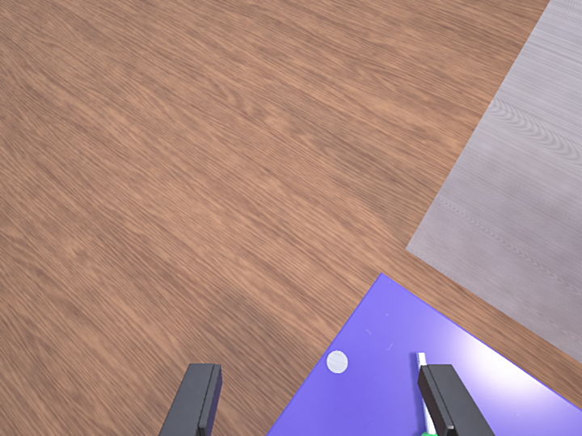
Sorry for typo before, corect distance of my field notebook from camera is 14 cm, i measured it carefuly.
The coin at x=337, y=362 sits 39 cm from the camera.
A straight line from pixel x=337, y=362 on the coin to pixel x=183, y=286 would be 92 cm long.
